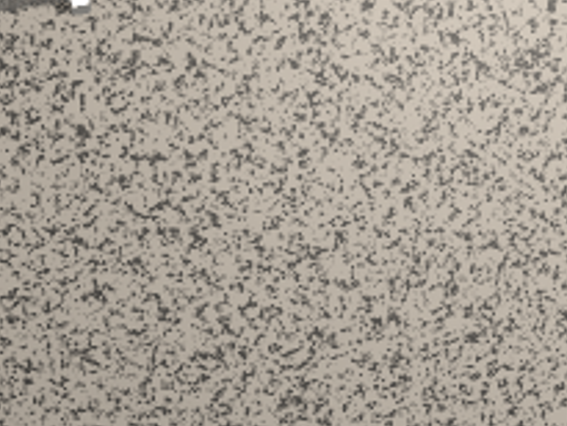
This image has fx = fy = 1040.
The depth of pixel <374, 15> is 308 mm.
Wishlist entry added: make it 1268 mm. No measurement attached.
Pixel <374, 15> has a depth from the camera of 308 mm.
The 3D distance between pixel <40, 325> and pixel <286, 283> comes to 78 mm.
